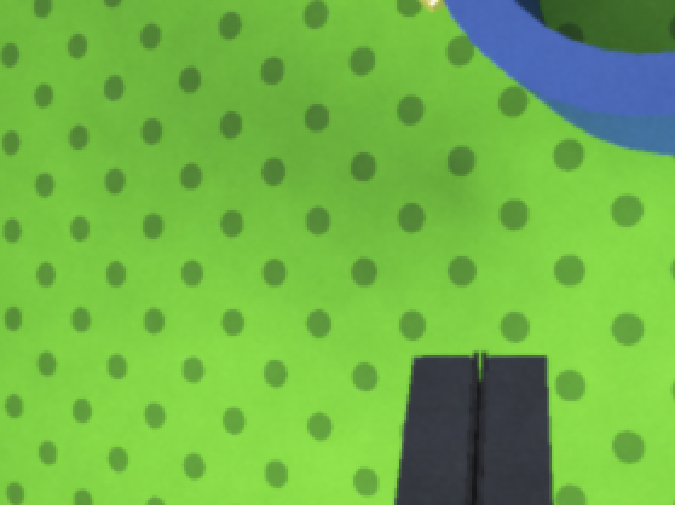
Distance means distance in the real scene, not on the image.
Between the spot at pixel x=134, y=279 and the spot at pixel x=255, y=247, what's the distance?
Approx. 4.6cm

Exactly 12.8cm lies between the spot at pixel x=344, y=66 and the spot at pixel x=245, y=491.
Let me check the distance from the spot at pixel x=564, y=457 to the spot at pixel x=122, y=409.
Approx. 14.4cm

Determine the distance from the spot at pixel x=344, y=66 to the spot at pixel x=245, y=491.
12.8cm

